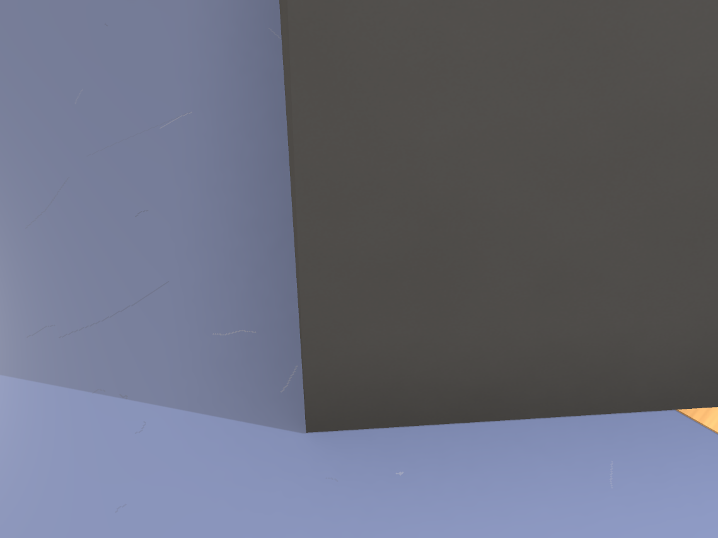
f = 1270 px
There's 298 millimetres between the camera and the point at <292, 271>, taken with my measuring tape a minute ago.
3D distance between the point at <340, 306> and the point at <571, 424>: 61 millimetres
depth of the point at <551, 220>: 226 millimetres
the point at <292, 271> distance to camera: 298 millimetres
